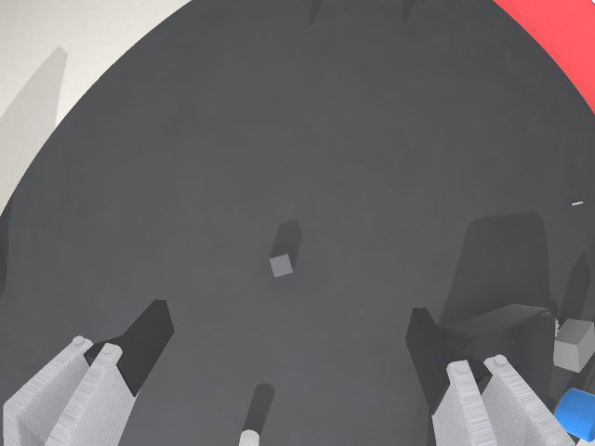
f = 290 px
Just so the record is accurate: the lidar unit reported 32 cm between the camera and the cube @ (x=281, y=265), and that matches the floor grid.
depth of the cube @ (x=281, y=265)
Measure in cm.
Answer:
32 centimeters.
